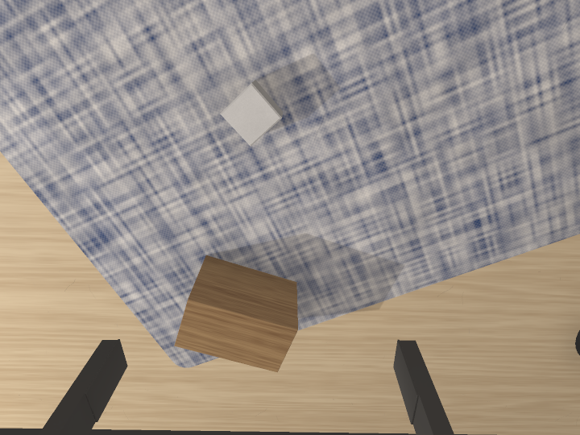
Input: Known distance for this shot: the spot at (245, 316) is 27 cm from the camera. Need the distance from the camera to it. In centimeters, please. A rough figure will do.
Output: 27 cm.
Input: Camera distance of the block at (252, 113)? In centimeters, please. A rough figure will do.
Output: 24 cm.
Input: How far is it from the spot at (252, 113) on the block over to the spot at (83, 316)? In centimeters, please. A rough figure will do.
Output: 28 cm.
